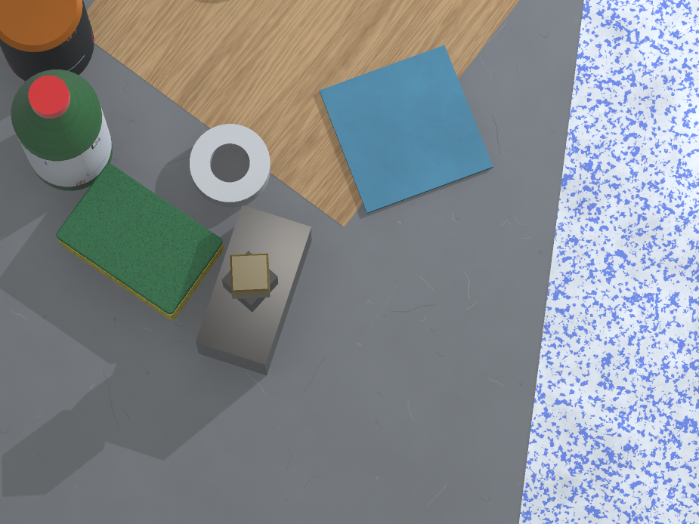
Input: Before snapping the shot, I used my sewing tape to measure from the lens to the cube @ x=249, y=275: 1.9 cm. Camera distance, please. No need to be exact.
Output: Roughly 1.9m. The 1.9 cm figure must have the wrong number or unit.
